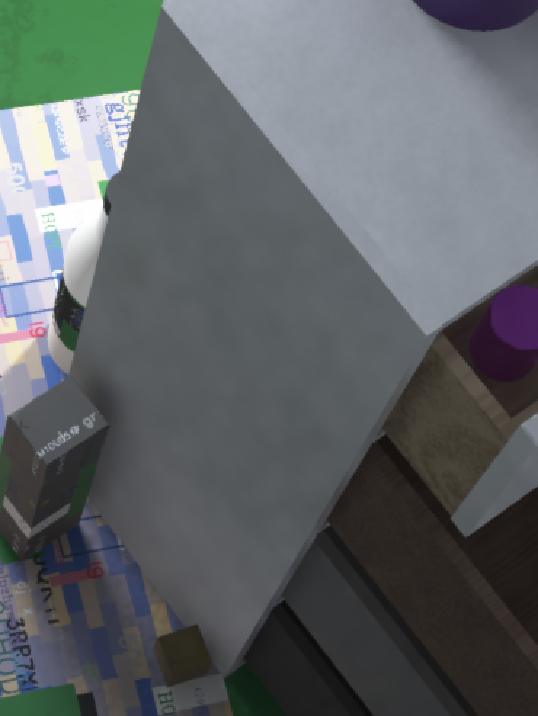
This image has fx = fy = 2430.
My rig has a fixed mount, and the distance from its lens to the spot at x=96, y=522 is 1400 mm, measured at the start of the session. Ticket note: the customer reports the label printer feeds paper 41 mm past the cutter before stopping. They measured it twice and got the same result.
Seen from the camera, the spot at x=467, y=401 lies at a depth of 955 mm.
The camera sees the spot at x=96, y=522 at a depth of 1400 mm.
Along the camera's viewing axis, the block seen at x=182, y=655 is 1353 mm out.
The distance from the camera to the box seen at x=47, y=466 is 1238 mm.
